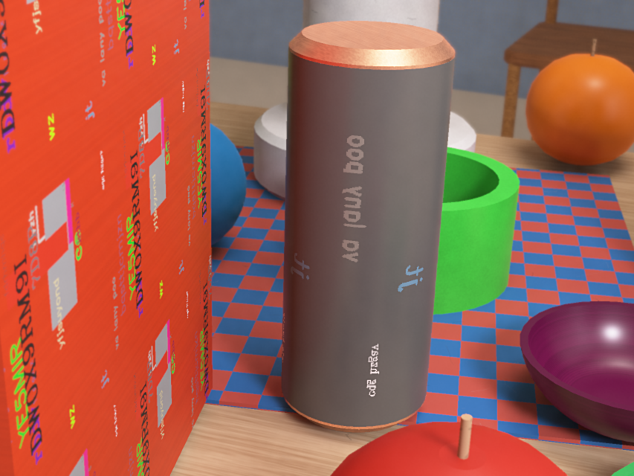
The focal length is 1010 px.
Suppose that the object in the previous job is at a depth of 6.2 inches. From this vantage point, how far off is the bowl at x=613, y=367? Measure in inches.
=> That's 15.3 inches.
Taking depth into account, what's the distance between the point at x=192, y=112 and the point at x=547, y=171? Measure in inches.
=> It's about 14.1 inches.
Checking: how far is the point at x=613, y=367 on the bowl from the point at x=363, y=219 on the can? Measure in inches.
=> My estimate is 5.3 inches.
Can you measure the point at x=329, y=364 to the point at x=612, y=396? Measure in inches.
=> Around 4.4 inches, point to point.
